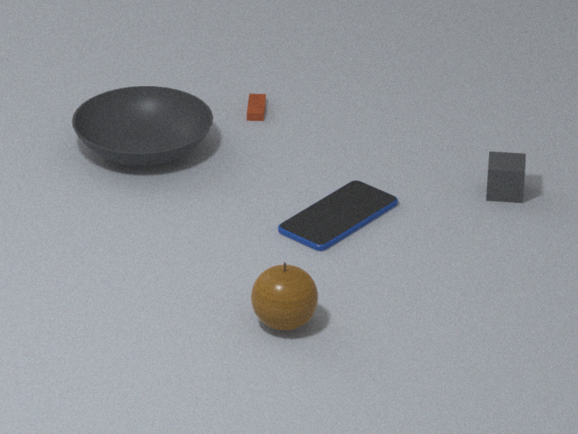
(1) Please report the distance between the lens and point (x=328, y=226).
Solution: 2.48 m
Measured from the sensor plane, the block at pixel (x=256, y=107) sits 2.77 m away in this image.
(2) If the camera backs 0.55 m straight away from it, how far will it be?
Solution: 3.32 m
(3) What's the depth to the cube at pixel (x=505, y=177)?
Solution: 2.58 m
